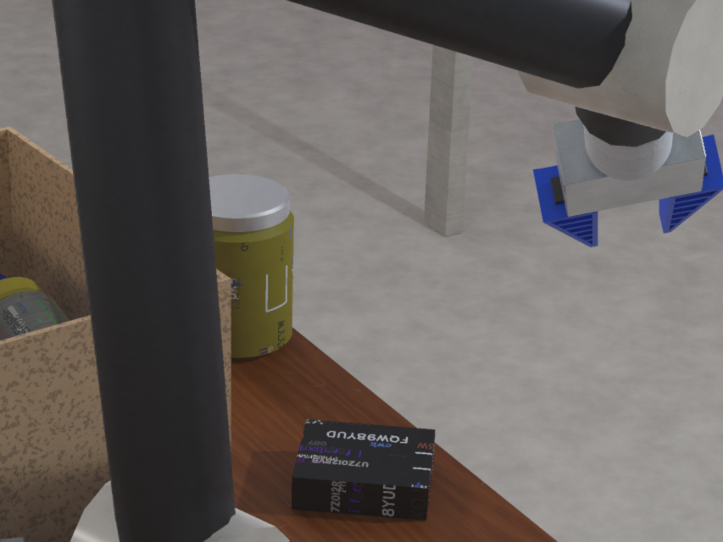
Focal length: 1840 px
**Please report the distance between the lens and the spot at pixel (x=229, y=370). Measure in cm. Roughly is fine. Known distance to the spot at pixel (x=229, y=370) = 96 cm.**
The answer is 96 cm.

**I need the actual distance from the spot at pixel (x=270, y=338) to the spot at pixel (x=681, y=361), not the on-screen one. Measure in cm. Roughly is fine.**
128 cm

